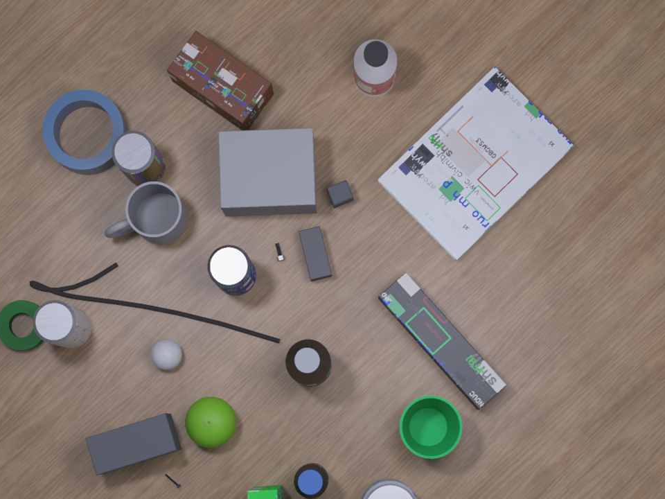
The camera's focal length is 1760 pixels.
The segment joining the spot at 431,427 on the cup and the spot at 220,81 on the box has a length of 0.52 metres.
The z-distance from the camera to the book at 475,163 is 2.27 metres.
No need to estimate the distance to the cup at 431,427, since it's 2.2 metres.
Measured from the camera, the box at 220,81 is 2.18 metres away.
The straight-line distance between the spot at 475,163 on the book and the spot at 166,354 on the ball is 0.46 metres.
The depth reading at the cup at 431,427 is 2.2 metres.
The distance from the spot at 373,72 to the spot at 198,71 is 0.22 metres.
